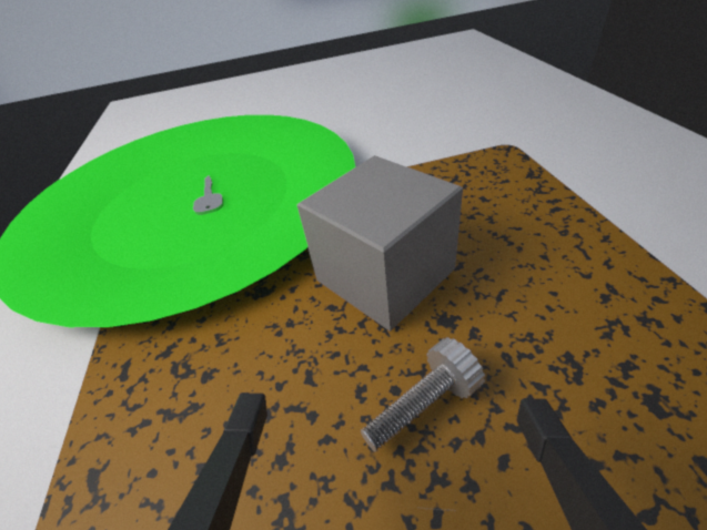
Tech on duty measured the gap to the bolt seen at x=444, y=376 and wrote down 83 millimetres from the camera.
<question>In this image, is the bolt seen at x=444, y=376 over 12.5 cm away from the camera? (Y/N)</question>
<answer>N</answer>
